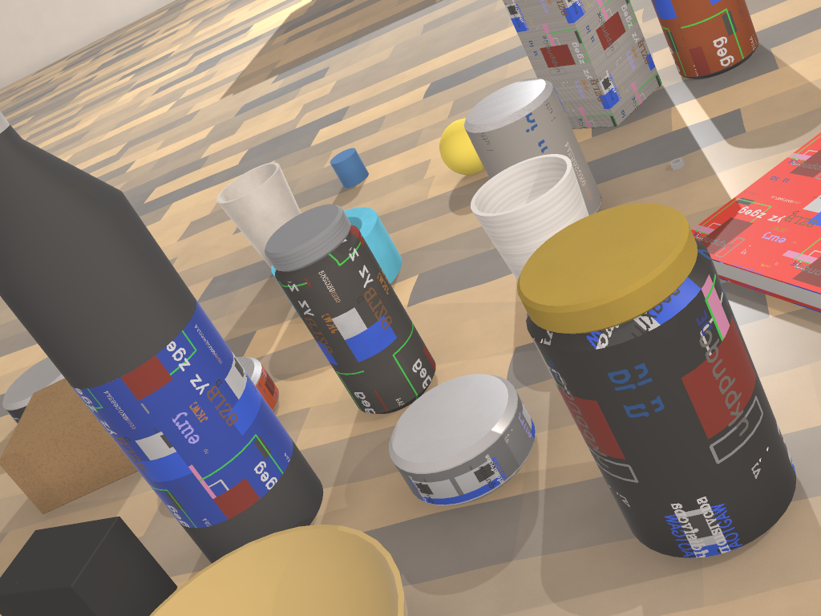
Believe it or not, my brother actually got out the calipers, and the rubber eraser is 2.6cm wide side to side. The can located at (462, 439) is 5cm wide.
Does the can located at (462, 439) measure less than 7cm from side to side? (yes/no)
yes
